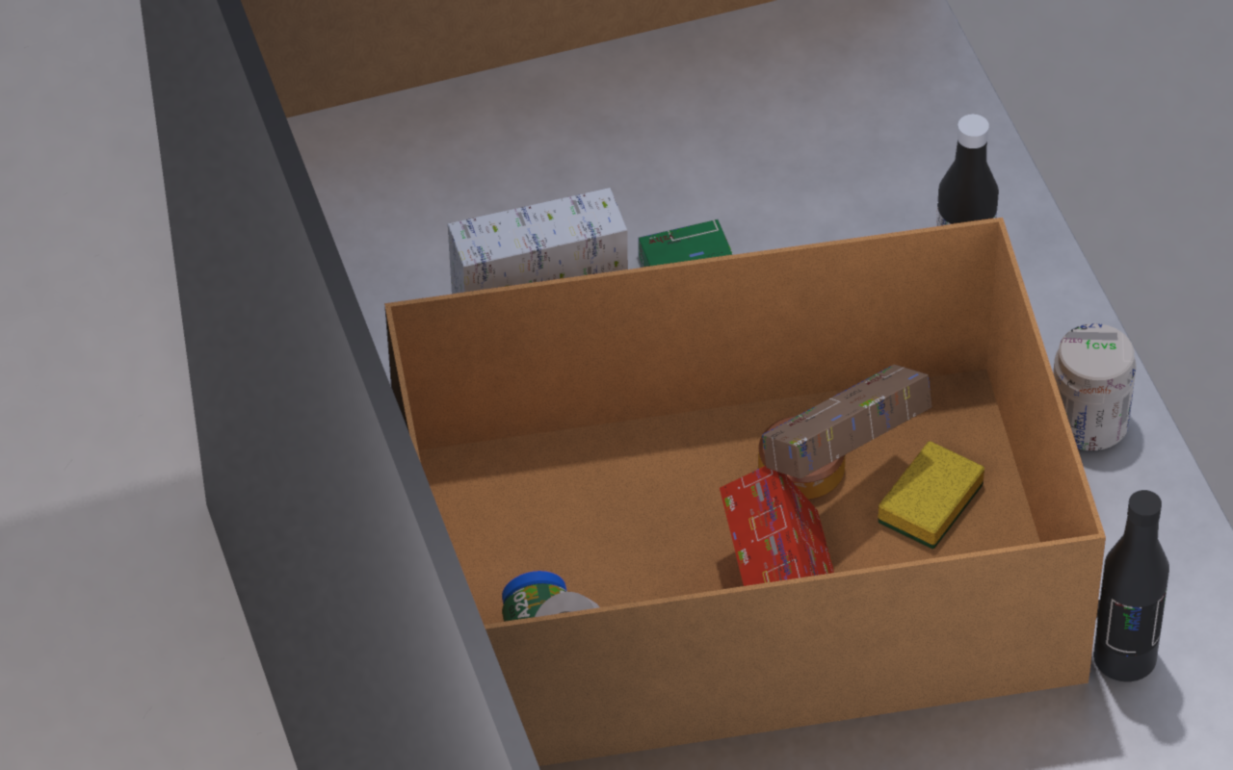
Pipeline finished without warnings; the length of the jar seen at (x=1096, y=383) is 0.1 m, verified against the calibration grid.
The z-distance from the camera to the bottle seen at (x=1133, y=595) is 3.12 m.
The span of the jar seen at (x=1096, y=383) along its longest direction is 0.1 m.
